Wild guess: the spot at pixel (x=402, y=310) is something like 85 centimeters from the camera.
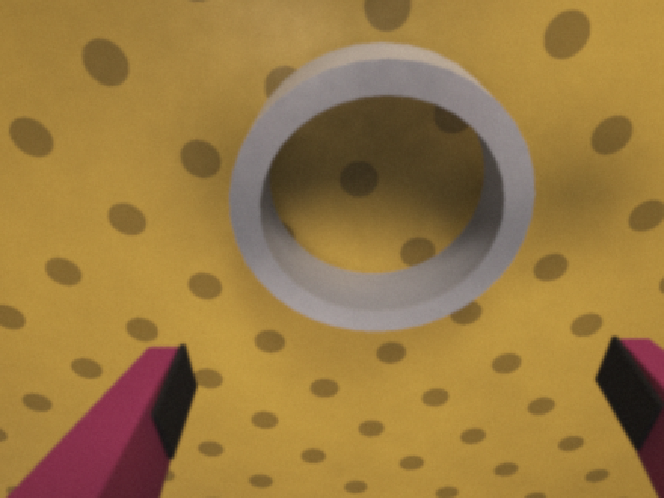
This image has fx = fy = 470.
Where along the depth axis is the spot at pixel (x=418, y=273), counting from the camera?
18 centimeters
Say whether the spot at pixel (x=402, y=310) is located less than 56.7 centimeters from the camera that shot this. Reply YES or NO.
YES
